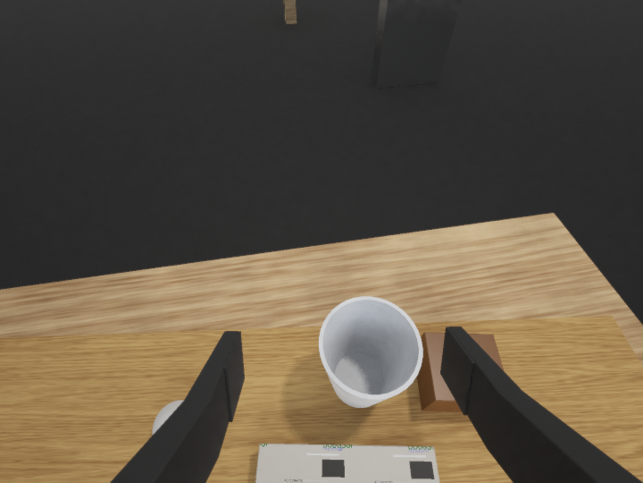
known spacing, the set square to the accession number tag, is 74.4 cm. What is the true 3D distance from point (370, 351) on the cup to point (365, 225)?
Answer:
About 111 cm, straight-line.
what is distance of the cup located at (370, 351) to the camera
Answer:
Around 32.8 cm.
